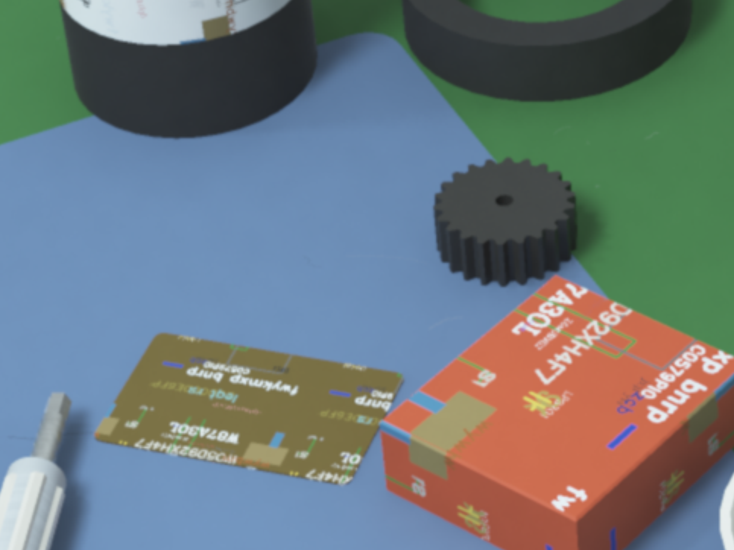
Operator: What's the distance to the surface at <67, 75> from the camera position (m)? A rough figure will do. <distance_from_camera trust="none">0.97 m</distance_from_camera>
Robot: 1.19 m.
